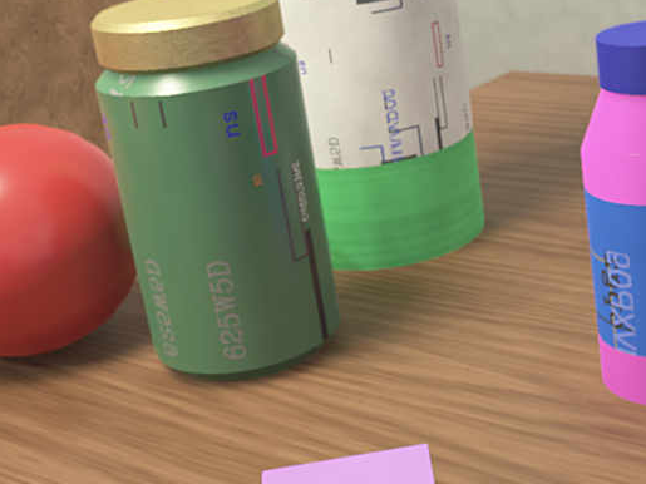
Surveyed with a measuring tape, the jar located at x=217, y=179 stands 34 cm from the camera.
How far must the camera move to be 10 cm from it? 24 cm
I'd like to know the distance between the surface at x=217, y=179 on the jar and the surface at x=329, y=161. 8.2 cm
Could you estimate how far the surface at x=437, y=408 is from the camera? 33.1 cm
